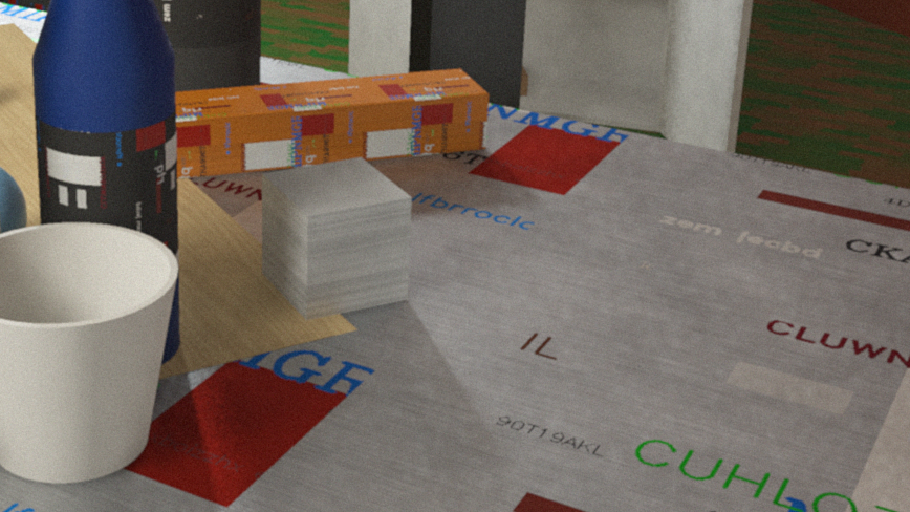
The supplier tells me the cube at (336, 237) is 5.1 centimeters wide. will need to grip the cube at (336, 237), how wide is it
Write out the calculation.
Real span ≈ 5.1 cm (given)
There's nothing to calculate: the width is 5.1 cm.
